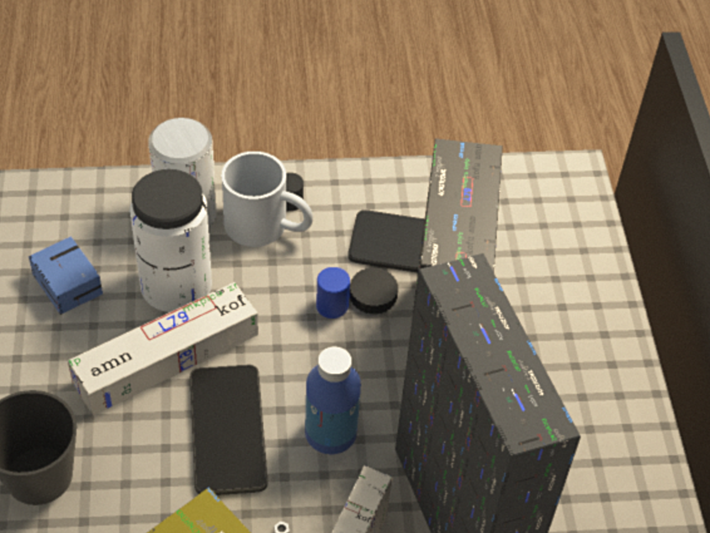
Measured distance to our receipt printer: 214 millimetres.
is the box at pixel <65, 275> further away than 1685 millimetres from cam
No.
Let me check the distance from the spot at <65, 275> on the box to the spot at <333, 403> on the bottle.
338 millimetres.
